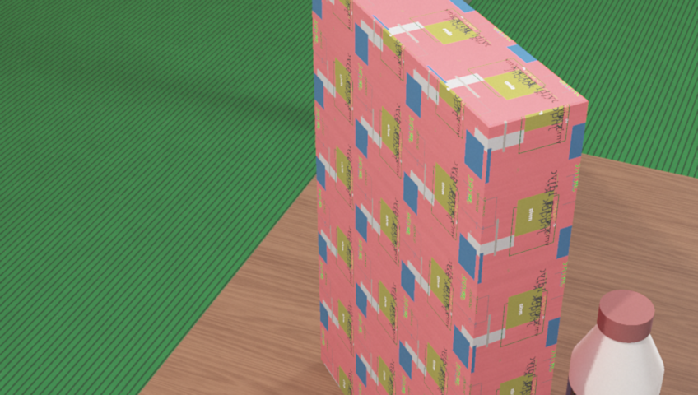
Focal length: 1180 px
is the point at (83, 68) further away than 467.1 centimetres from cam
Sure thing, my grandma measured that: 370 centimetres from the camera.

no

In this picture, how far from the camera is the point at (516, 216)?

about 69.7 centimetres

